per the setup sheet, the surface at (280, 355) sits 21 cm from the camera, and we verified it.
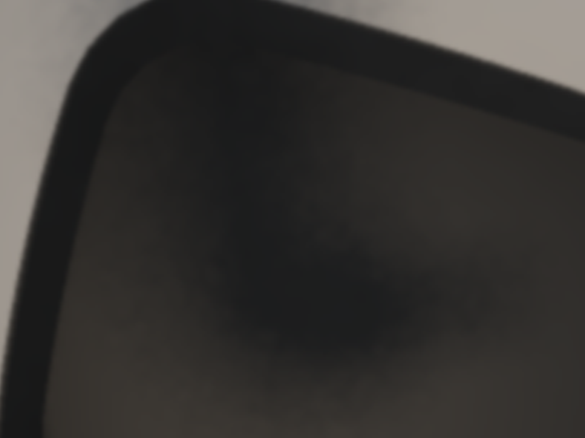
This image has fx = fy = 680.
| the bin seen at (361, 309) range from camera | 21 cm. |
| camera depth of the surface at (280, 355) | 21 cm. |
